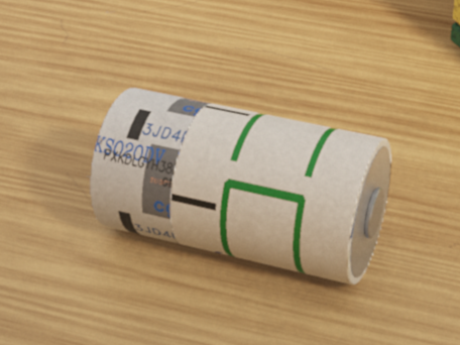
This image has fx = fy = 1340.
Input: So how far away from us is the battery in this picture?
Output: Around 28.7 centimetres.
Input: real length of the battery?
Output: Around 6.6 centimetres.
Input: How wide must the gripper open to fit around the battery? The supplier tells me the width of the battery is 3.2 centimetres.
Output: 3.2 centimetres.
